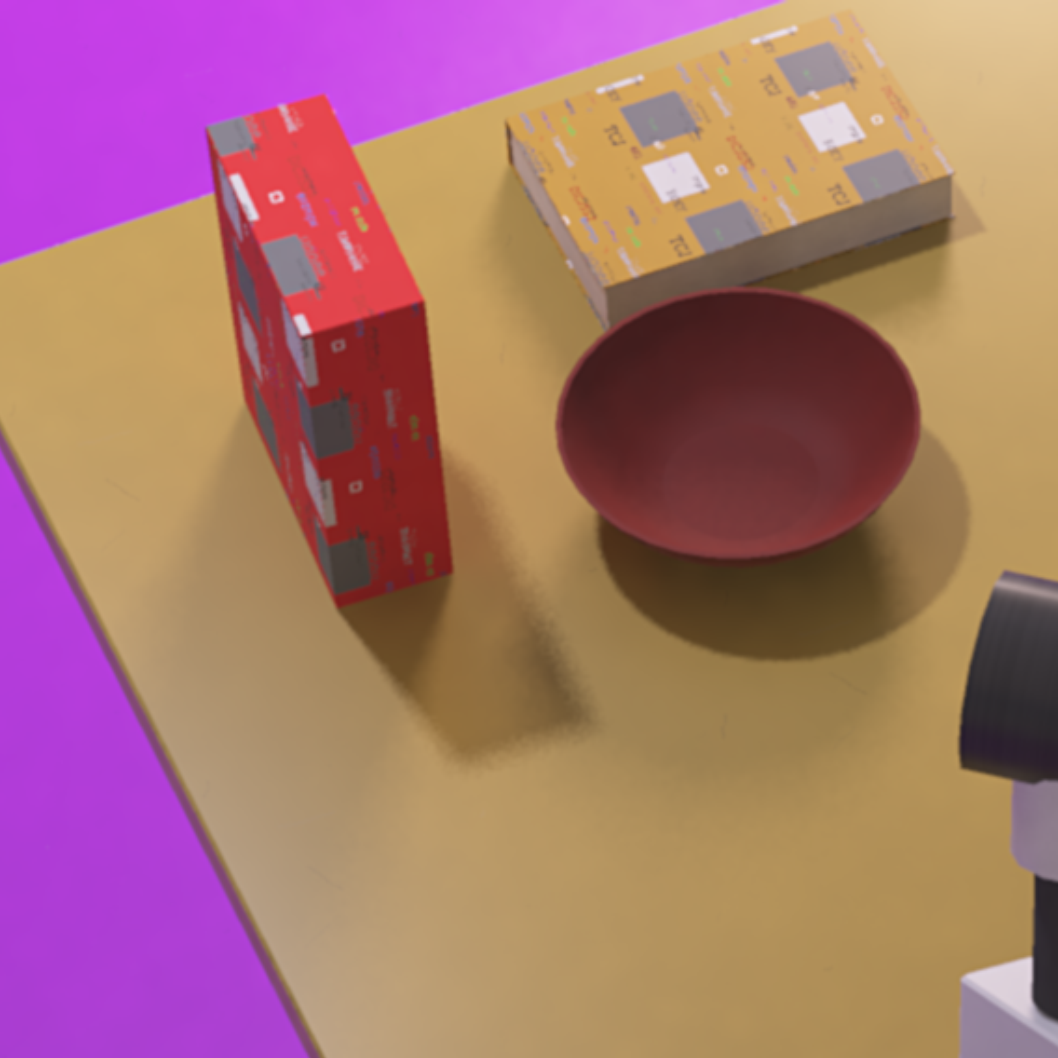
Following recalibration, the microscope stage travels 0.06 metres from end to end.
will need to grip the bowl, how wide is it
Approximately 0.19 metres.
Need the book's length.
Approximately 0.21 metres.
